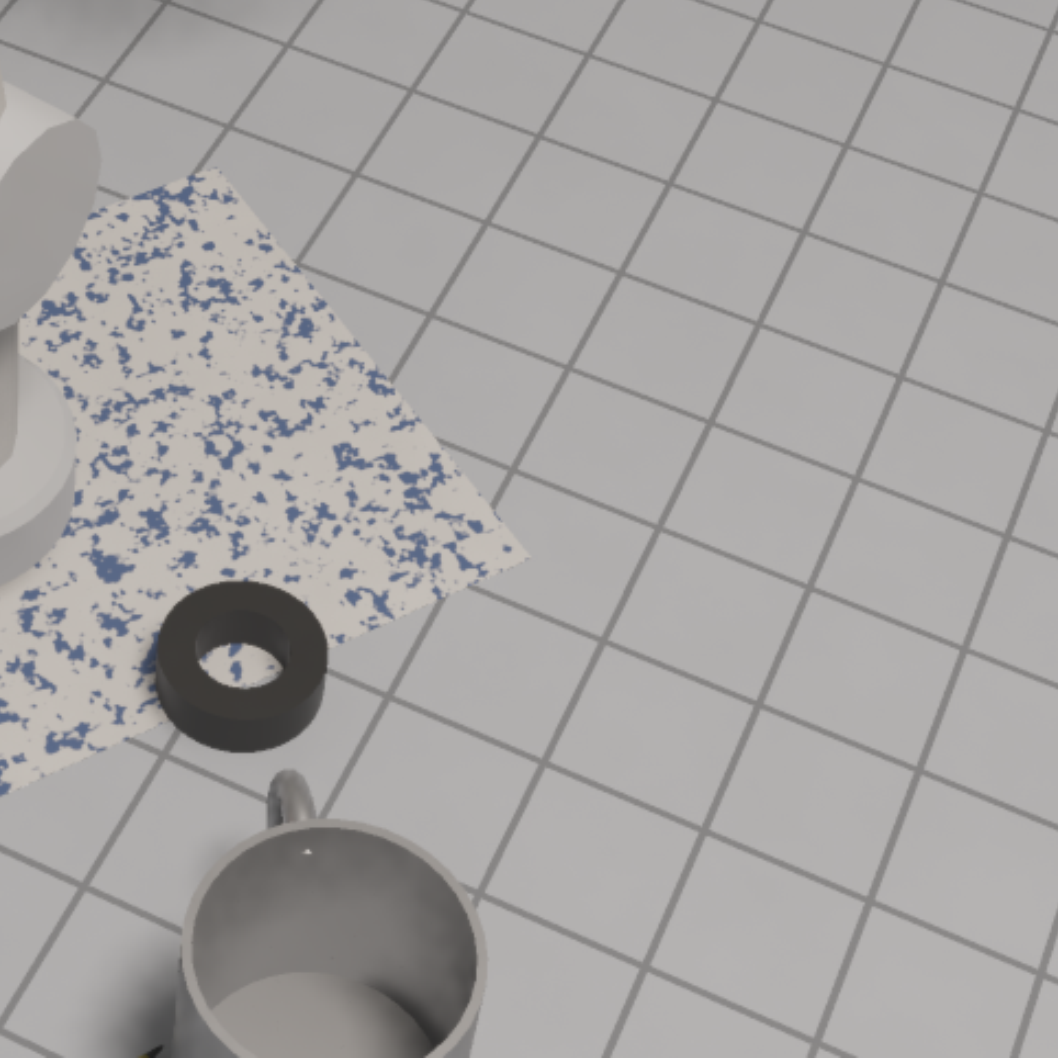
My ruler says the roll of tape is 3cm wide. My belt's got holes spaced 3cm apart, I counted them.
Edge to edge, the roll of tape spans 3cm.
